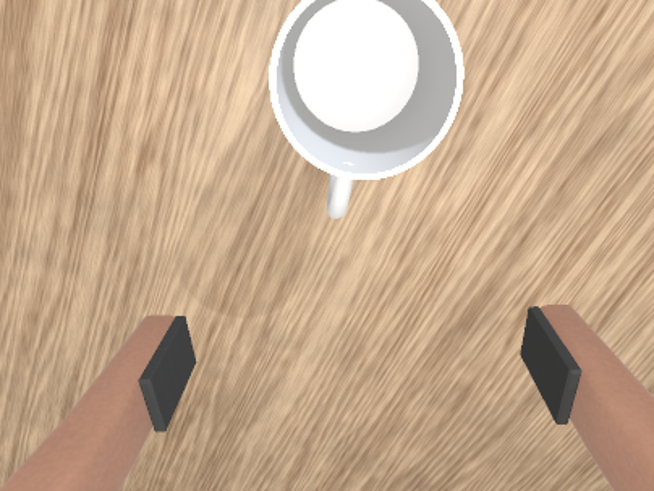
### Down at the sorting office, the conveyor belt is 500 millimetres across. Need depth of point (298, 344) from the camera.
387 millimetres.

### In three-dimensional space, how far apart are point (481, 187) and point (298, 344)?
198 millimetres.

